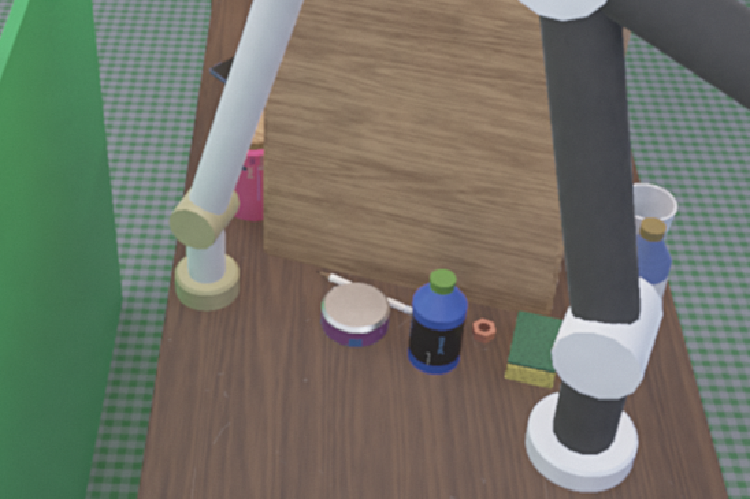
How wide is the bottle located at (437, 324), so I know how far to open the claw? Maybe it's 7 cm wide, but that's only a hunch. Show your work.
Distance ≈ 148.2 cm
Edges: (411, 318), (464, 324)
Size in the image = √((464 - 411)² + (324 - 318)²) = 53 px
Focal length ≈ 1260 px
Actual size = distance × size in the image / focal length = 148.2 × 53 / 1260 = 6.2 cm
